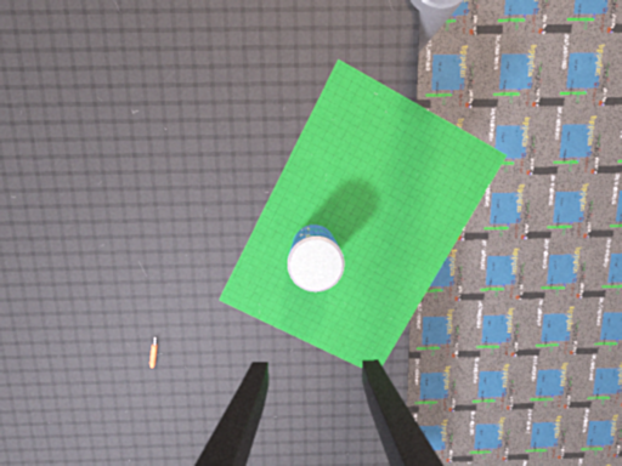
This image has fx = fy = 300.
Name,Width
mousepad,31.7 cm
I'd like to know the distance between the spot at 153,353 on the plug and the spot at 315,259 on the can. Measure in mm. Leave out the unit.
334
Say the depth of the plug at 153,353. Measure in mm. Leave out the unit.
479
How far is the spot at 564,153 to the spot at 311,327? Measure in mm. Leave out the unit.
1523
